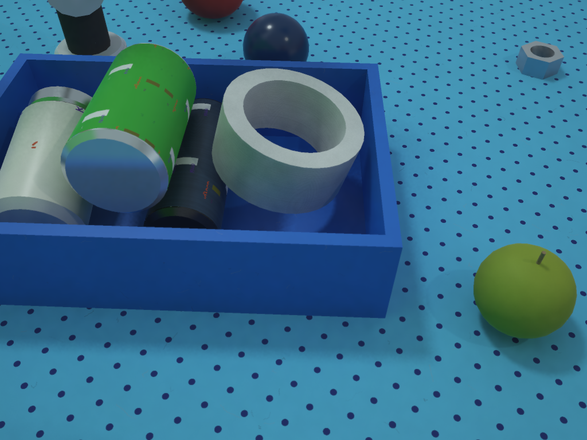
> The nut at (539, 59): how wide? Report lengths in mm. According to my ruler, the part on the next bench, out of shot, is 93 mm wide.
44 mm.
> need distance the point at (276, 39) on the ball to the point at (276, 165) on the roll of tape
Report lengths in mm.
210 mm.
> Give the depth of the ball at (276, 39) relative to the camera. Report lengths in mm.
514 mm.
